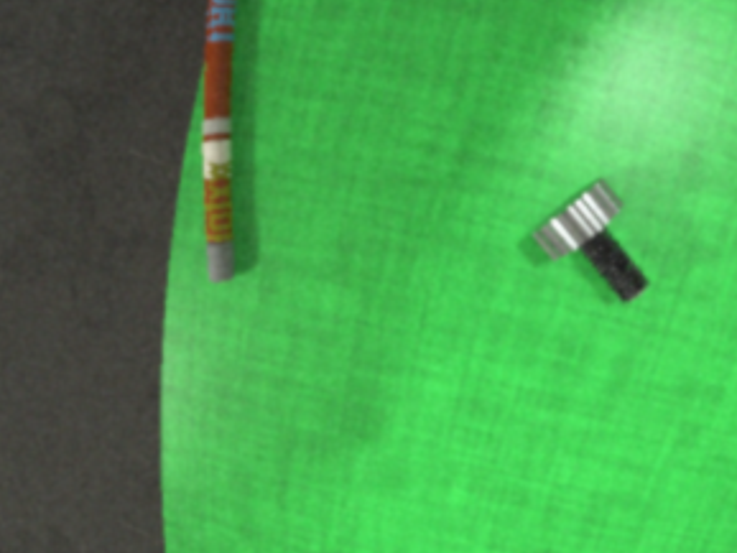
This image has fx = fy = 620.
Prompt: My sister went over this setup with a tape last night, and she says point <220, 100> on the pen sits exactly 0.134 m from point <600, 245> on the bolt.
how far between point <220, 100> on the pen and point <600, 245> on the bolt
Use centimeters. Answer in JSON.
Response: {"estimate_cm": 13.4}

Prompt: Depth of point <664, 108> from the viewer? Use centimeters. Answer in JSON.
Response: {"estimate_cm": 18.1}

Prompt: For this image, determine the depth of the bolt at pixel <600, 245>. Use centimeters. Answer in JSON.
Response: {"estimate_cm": 17.5}

